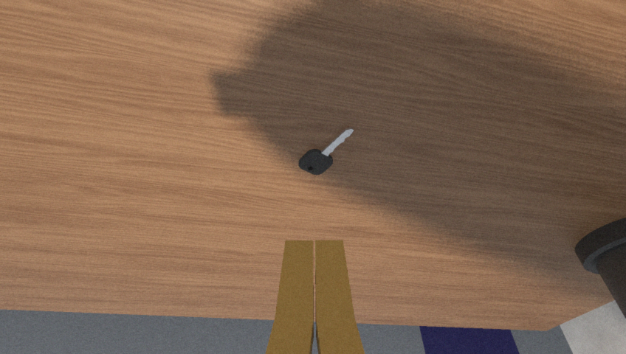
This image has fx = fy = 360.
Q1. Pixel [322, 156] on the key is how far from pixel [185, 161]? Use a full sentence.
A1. Going straight from pixel [322, 156] on the key to pixel [185, 161] covers 9.4 centimetres.

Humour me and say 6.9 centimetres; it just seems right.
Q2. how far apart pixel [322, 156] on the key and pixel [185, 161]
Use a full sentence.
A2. The 3D distance between pixel [322, 156] on the key and pixel [185, 161] comes to 9.4 centimetres.

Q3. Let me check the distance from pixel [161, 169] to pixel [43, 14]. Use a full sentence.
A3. The 3D distance between pixel [161, 169] and pixel [43, 14] comes to 11.3 centimetres.

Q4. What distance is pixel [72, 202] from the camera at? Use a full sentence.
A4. The camera sees pixel [72, 202] at a depth of 27.7 centimetres.

